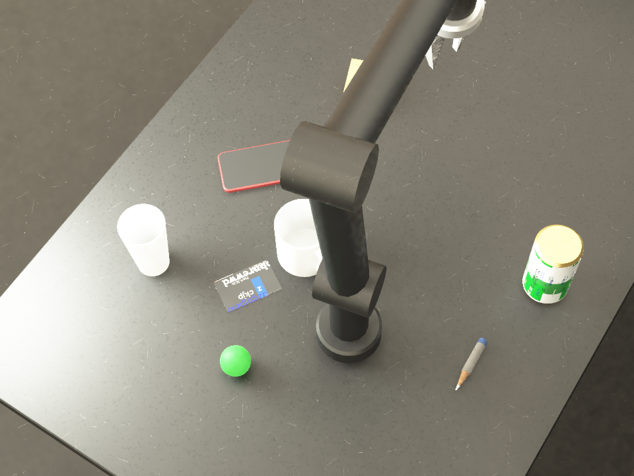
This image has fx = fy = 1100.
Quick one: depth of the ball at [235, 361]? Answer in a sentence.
Relative to the camera, the ball at [235, 361] sits at a depth of 1.49 m.
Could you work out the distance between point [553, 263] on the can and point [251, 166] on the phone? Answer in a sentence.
From point [553, 263] on the can to point [251, 166] on the phone it is 0.49 m.
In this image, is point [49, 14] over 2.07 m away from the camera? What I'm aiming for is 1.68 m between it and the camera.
yes
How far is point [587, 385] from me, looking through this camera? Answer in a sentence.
The distance from the camera to point [587, 385] is 2.4 m.
